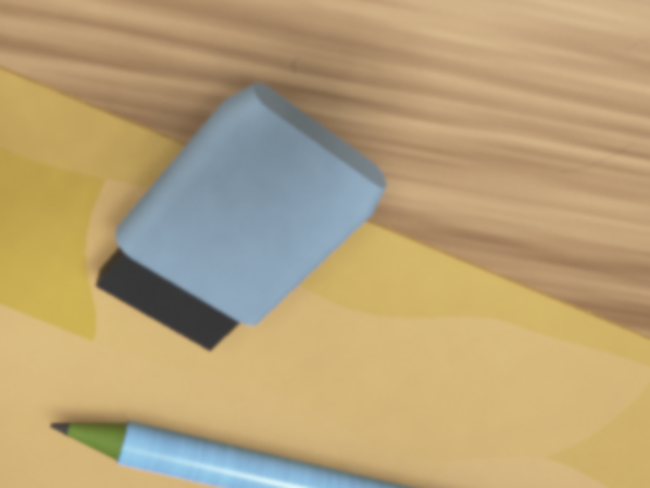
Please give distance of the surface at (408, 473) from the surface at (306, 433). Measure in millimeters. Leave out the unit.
29

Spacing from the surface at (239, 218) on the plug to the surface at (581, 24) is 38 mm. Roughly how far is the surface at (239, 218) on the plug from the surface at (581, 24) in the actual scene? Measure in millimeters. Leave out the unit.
38

